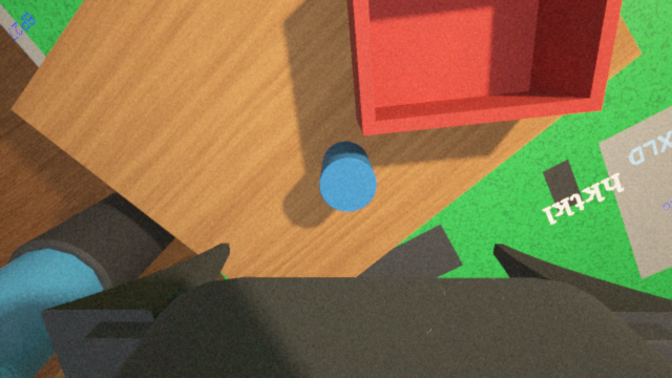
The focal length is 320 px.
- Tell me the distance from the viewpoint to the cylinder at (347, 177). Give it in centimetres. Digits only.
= 21.2
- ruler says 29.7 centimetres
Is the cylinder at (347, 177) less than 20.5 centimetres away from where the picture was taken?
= No.
